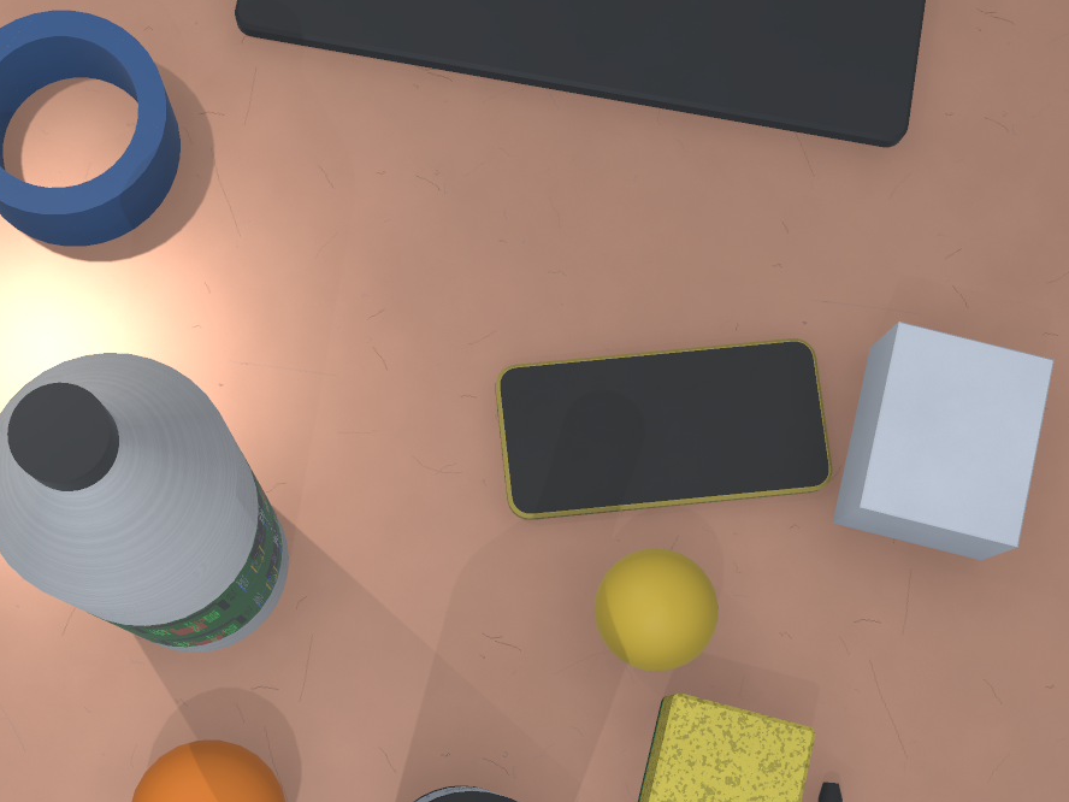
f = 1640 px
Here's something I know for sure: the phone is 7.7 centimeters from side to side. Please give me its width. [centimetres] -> No need to estimate: it's 7.7 cm.
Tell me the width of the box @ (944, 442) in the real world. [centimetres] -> 8.3 cm wide.
